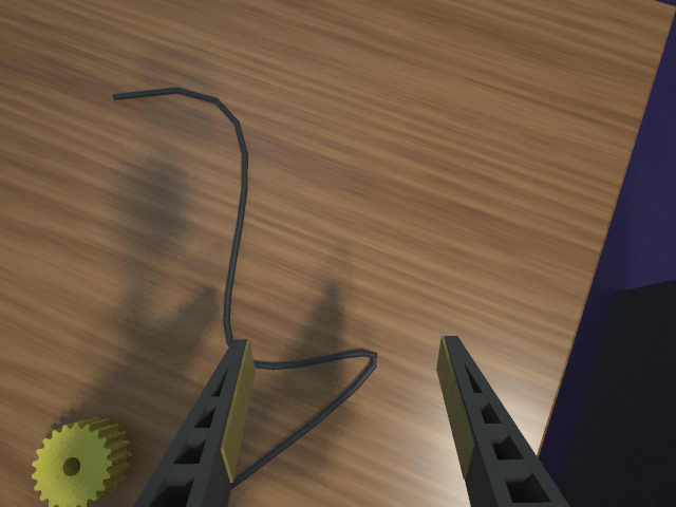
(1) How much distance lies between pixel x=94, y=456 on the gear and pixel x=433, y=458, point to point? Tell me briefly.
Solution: Somewhere around 6.9 in.
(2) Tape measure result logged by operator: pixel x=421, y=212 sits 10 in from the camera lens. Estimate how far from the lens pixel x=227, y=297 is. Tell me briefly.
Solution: That's 9.6 in.
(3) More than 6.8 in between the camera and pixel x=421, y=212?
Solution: Yes.
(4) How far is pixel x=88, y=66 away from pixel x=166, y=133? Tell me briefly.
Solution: It comes to 3 in.
